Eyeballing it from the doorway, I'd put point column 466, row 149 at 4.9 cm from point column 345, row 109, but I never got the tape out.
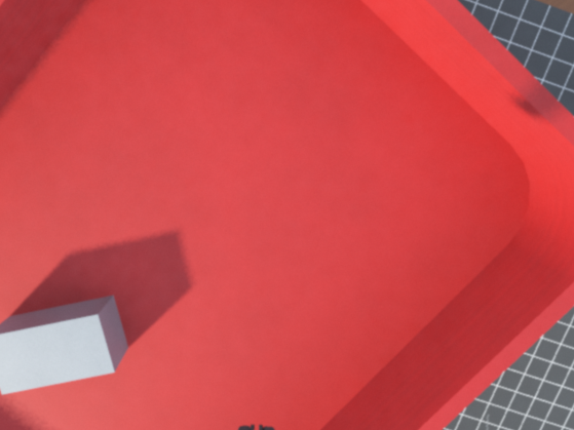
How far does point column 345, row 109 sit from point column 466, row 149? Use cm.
4.6 cm
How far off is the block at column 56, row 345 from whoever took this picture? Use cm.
17.1 cm
